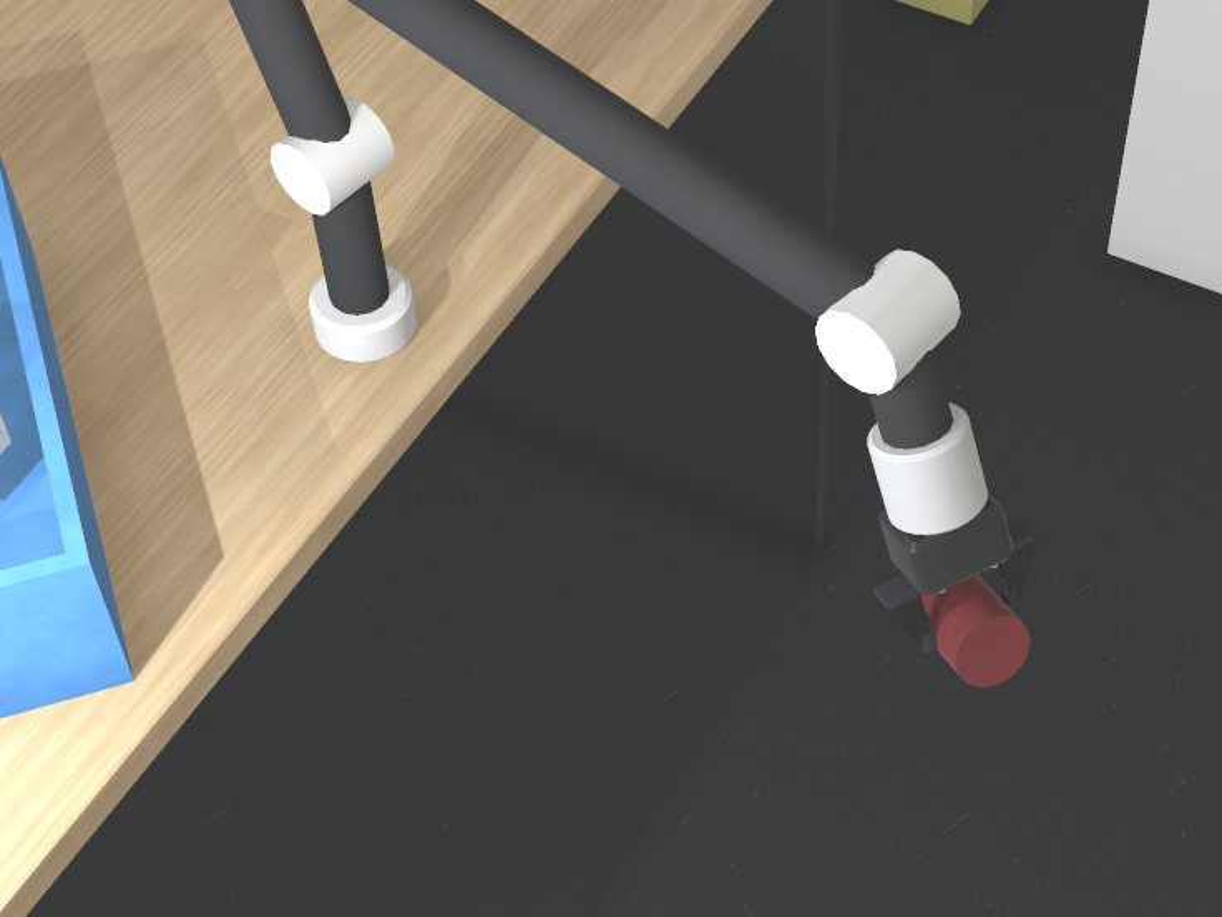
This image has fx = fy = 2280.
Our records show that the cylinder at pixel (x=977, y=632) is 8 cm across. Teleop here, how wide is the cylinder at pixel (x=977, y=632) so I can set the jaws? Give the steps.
Real size ≈ 8.0 cm, as given
There's nothing to calculate: the width is 8.0 cm.
